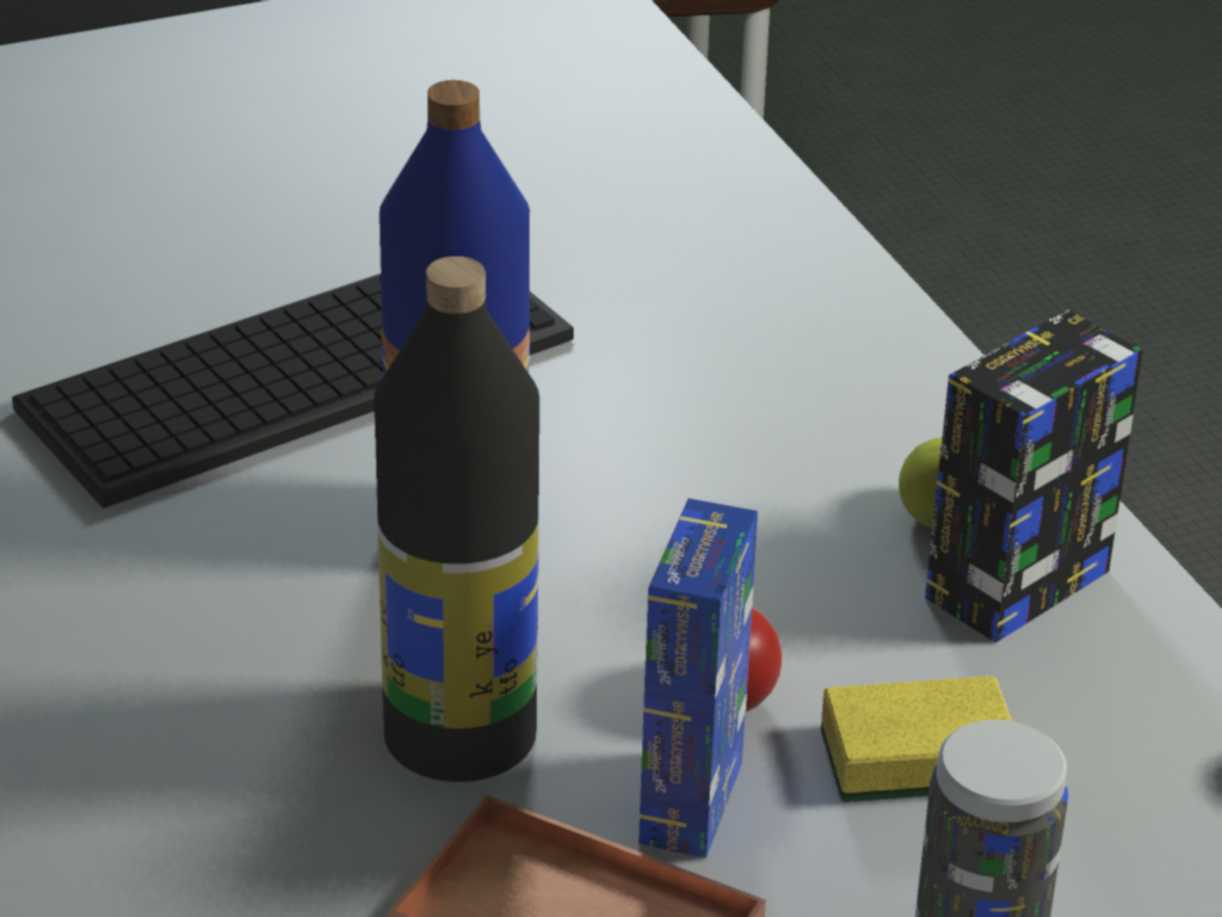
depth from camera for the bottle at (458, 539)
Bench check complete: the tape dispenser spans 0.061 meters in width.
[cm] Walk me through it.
Physical size ≈ 8.7 cm
Endpoints: (377, 519), (538, 519)
Size in pixels = 538 - 377 = 161 px
Focal length ≈ 2980 px
Distance = focal length · physical size / size in pixels = 2980 · 8.7 / 161 = 161.0 cm
